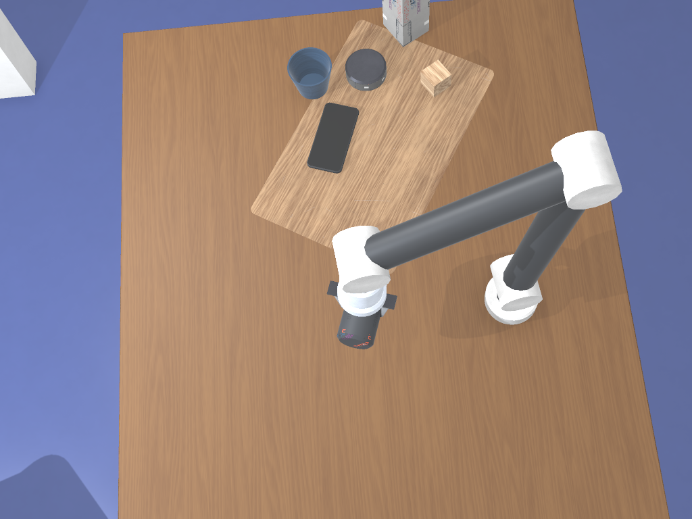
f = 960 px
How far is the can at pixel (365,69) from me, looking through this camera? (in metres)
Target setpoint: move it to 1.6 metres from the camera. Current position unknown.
1.97 metres
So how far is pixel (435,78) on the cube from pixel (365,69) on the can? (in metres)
0.15 metres
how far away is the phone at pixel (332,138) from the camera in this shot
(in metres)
1.95 metres
